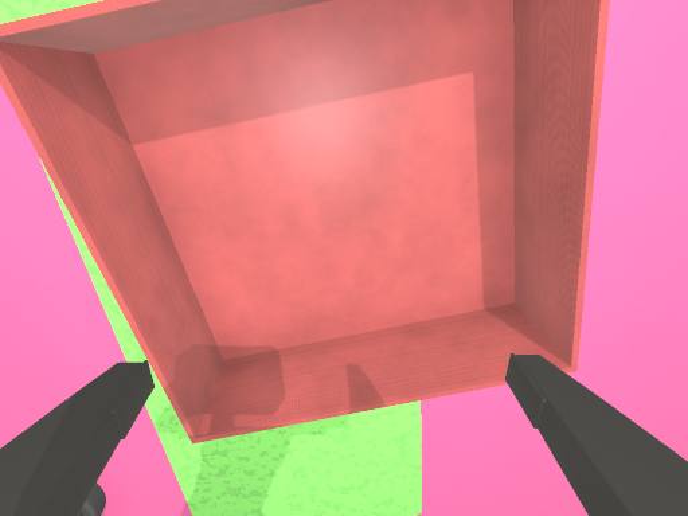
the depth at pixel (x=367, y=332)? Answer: 12.8 in
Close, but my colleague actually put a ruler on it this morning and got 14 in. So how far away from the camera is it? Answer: 14 in
